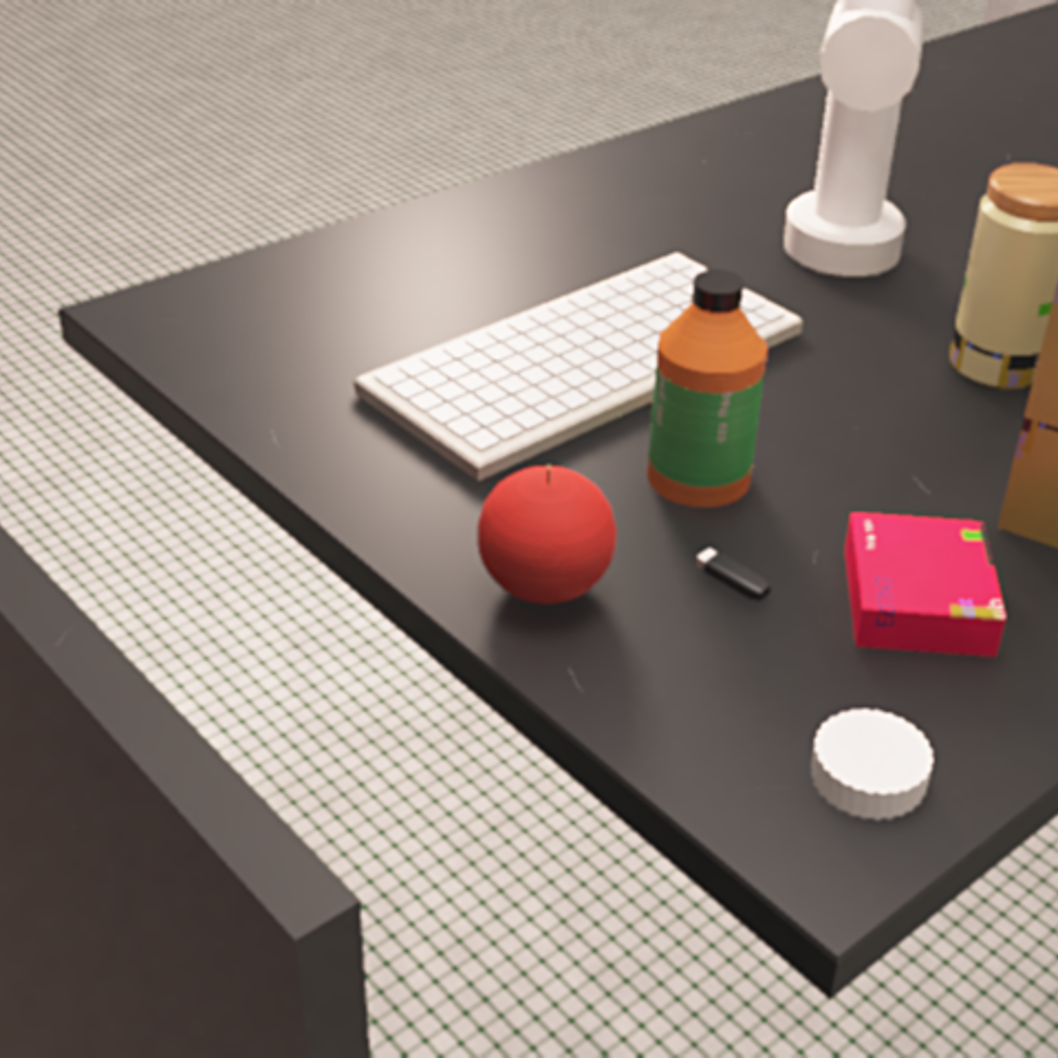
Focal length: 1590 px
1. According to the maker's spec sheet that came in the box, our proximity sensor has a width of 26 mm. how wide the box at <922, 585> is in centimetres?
8.2 centimetres.
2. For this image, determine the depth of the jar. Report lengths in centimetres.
105.5 centimetres.
